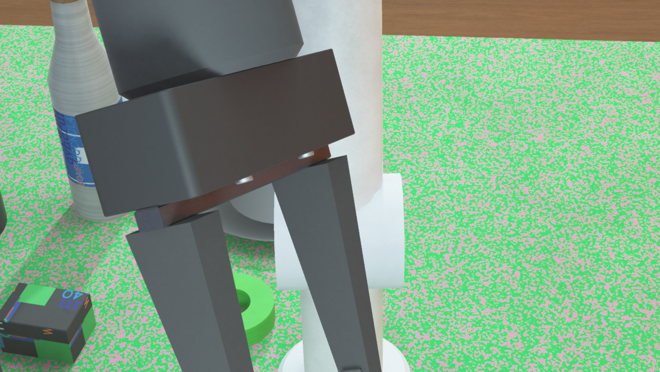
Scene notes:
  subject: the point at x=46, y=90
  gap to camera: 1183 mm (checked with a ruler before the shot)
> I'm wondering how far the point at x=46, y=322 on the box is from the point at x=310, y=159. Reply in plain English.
I get 552 mm.
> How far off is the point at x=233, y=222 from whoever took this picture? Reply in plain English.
It's 973 mm away.
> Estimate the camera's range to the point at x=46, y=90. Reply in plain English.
Depth: 1183 mm.
